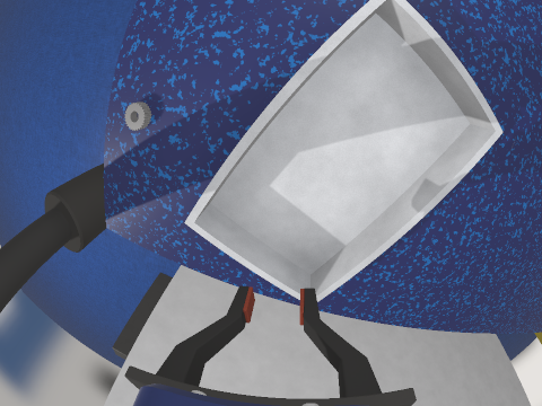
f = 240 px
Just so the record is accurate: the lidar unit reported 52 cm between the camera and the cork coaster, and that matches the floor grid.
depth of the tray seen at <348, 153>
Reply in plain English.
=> 16.3 cm or so.
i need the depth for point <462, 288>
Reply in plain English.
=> It's roughly 20.6 cm from the lens.
